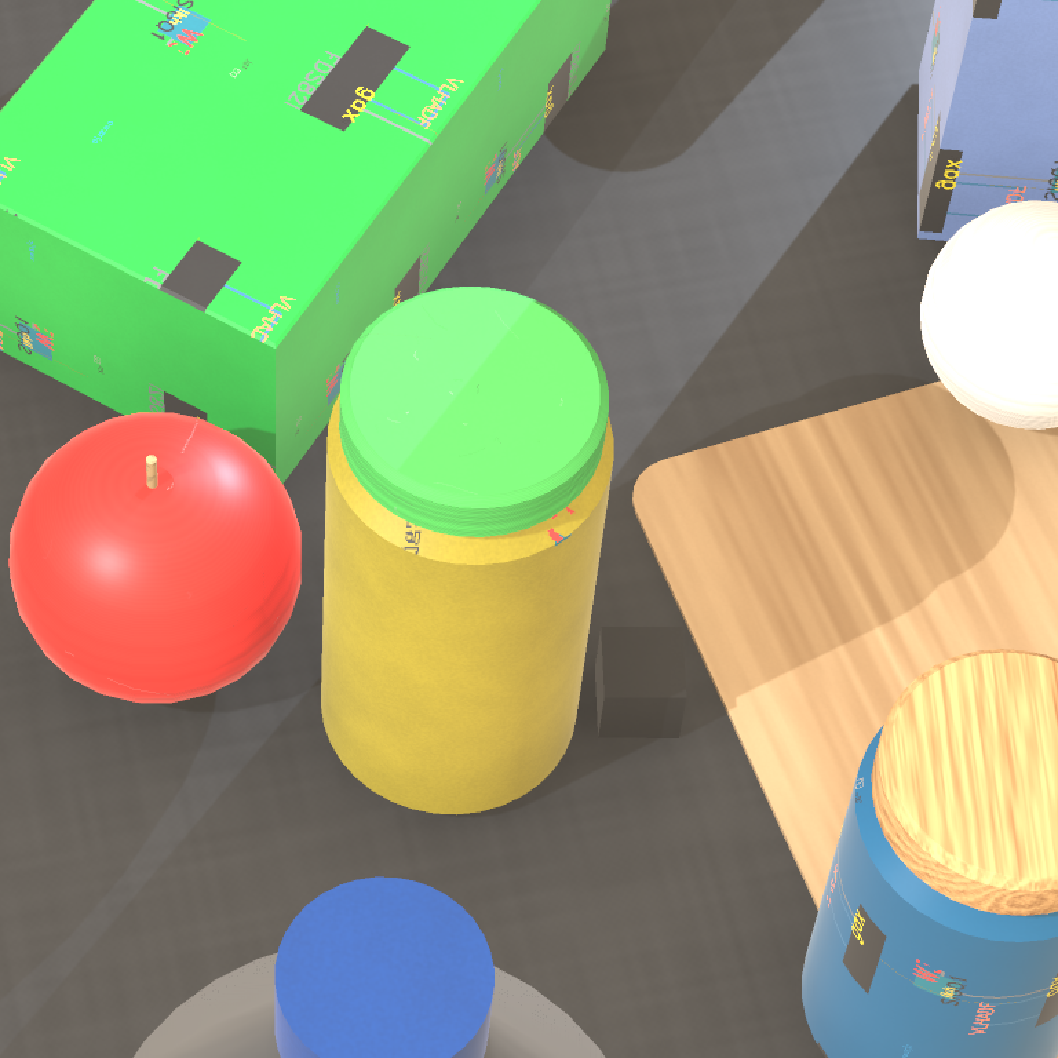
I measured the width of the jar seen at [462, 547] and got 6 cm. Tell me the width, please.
6 cm
